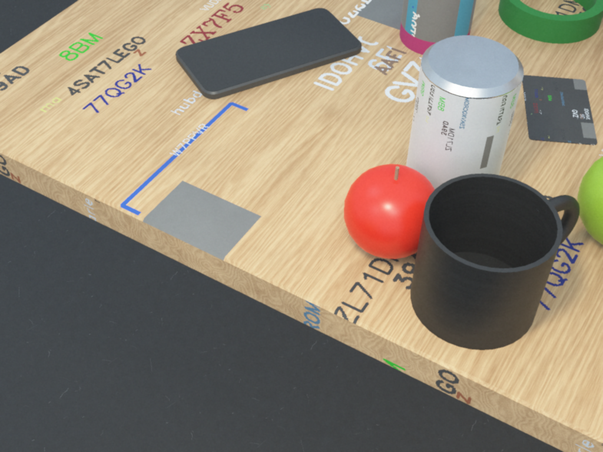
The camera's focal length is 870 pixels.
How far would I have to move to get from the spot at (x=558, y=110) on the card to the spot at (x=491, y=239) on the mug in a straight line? Straight line: 0.186m.
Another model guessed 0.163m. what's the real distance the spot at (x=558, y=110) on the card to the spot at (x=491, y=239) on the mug Roughly 0.186m.
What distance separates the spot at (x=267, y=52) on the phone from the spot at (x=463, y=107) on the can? It comes to 0.259m.
